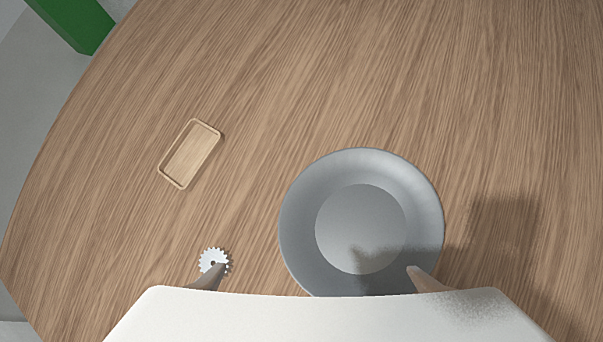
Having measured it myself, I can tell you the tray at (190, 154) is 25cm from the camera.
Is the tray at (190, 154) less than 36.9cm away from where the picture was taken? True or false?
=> True
